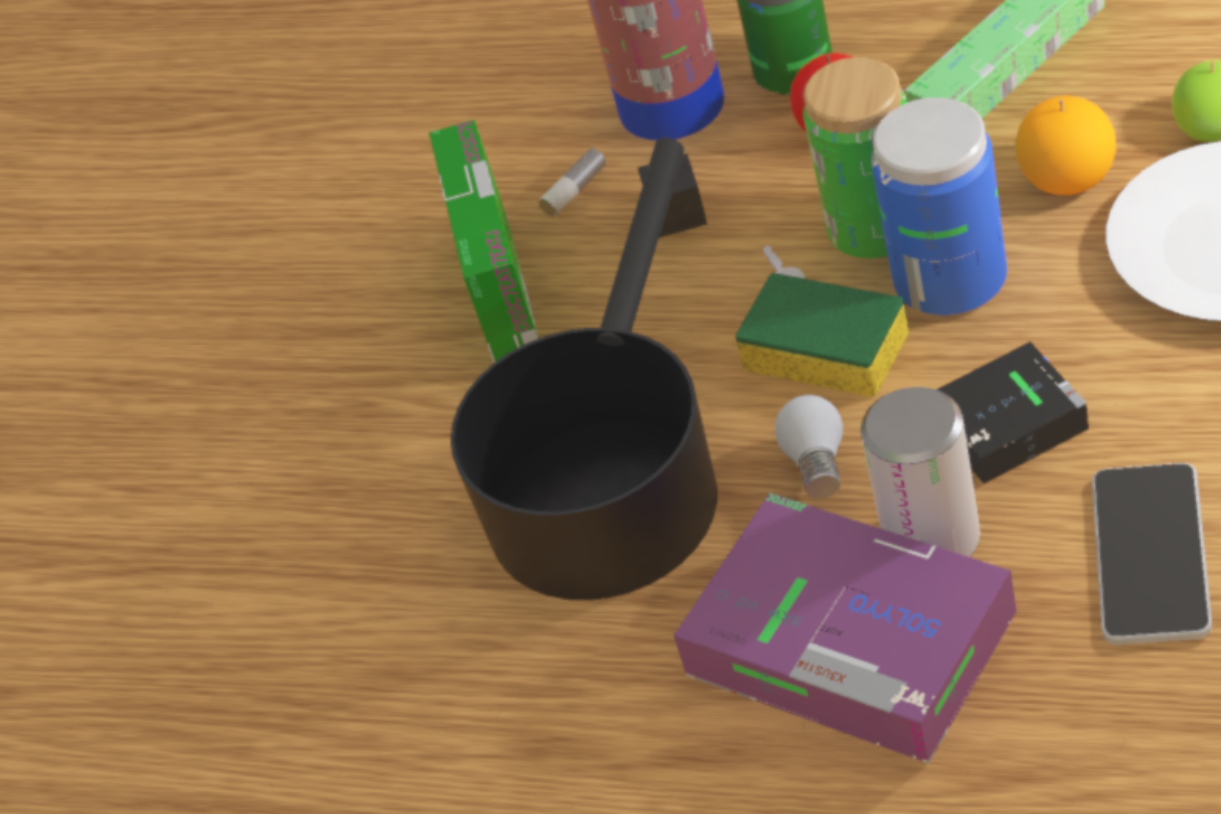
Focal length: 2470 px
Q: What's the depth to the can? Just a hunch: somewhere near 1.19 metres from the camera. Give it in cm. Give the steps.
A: Physical size ≈ 10.3 cm
Opposite edges: (905, 389), (930, 542)
Apparent size = √((930 - 905)² + (542 - 389)²) = 155 px
Distance from the camera = focal length × physical size / apparent size = 2470 × 10.3 / 155 = 164.1 cm
